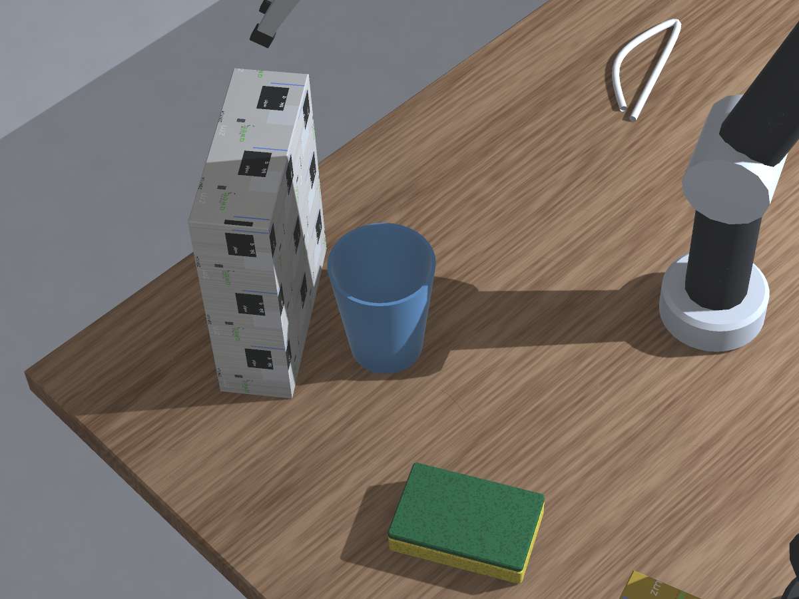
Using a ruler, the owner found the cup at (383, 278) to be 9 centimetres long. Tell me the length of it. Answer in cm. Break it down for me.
Actual size ≈ 9.0 cm (as stated)
There's nothing to calculate: the length is 9.0 cm.
